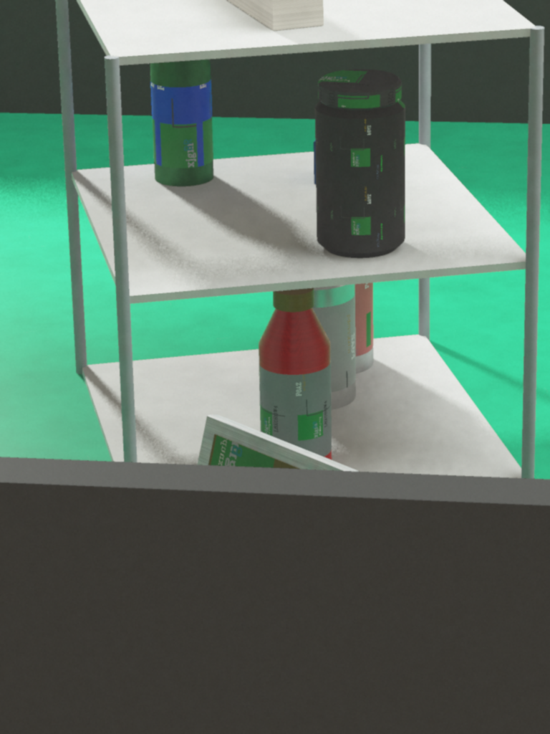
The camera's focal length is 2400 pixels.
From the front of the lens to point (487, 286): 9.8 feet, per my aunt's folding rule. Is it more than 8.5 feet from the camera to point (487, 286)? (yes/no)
Yes.

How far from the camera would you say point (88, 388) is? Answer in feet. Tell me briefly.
The distance from the camera to point (88, 388) is 8.8 feet.

